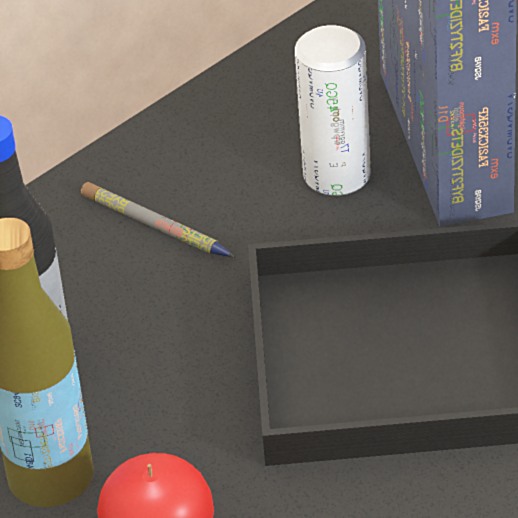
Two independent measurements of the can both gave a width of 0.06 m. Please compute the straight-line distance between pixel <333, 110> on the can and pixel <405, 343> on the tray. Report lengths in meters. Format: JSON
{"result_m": 0.22}
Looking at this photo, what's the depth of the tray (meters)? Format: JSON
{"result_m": 2.05}
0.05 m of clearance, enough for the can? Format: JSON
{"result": false}
